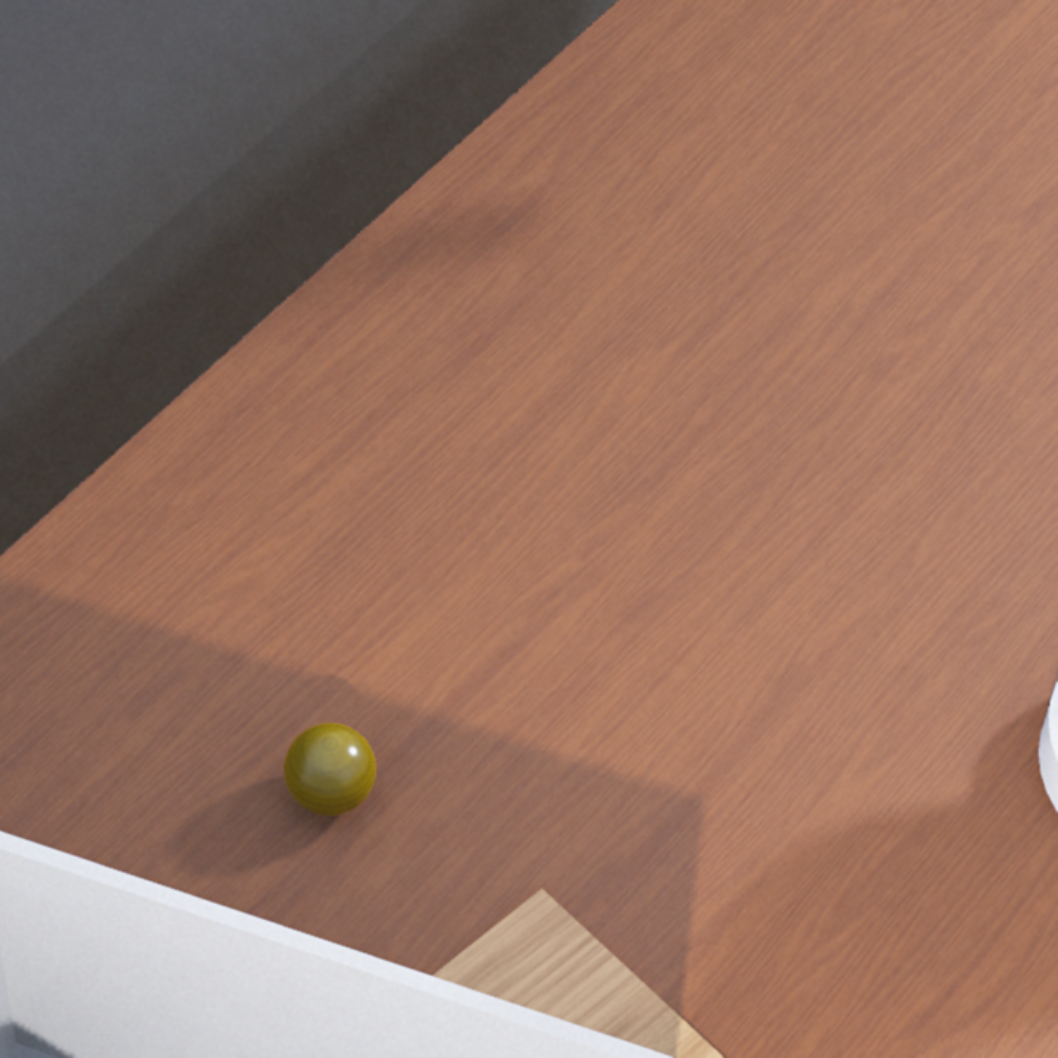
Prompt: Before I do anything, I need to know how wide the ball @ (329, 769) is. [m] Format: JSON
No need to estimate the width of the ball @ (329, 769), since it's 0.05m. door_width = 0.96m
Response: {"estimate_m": 0.05}

